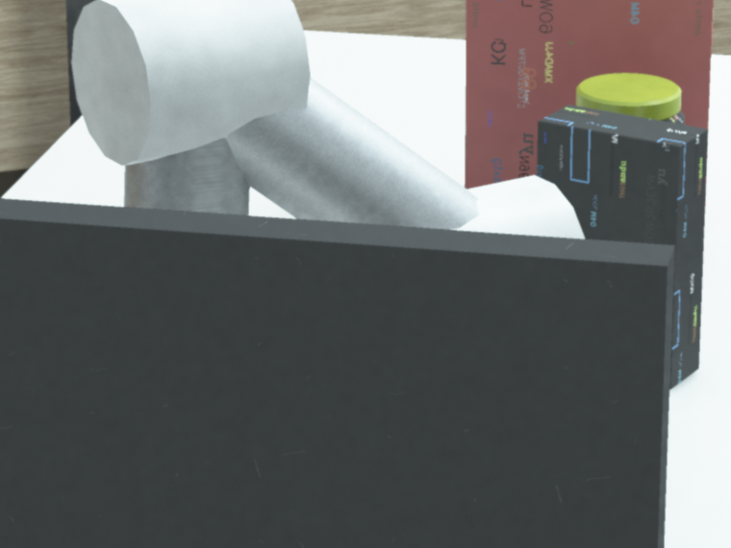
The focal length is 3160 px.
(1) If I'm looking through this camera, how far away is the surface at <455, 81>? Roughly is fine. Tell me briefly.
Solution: Estimated at 2.5 metres.
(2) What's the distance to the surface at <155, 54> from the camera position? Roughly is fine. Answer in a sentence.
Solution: The surface at <155, 54> sits about 1.4 metres away.
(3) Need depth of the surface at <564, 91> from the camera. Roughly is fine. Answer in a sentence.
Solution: The camera is 2.2 metres from the surface at <564, 91>.
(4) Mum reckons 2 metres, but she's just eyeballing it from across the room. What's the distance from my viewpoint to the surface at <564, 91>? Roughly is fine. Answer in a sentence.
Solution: That's 2.2 metres.
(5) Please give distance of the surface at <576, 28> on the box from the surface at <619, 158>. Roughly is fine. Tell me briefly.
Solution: approx 0.3 metres
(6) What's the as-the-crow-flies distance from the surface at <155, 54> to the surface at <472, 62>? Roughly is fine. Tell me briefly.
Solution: Around 0.8 metres.
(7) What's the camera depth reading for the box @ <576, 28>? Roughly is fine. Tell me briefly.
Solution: About 2.2 metres from the camera.
